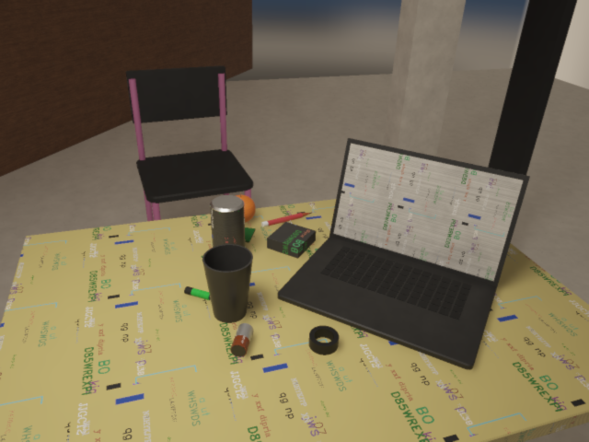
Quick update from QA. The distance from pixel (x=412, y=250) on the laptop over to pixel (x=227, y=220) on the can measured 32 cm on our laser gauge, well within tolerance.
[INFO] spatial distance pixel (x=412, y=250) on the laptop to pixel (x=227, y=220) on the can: 32 cm.
